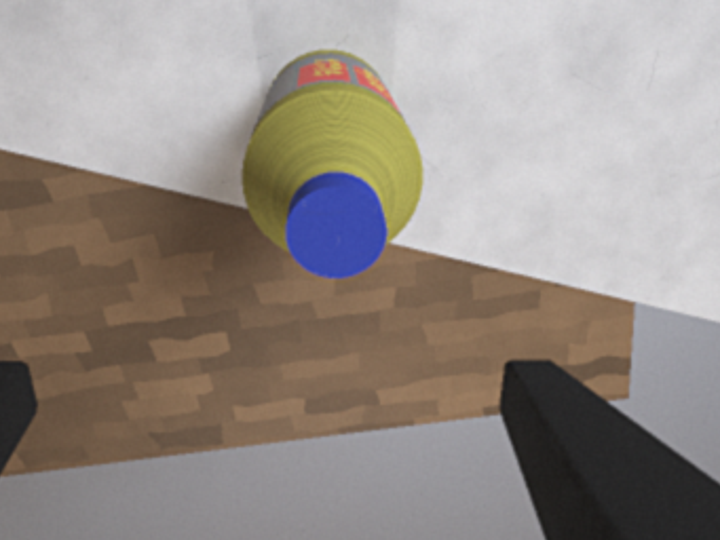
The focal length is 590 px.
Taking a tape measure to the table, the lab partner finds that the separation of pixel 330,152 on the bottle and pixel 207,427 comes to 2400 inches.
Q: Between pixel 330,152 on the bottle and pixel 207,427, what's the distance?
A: About 10.9 inches, going by the photo. Is 2400 inches a typo?
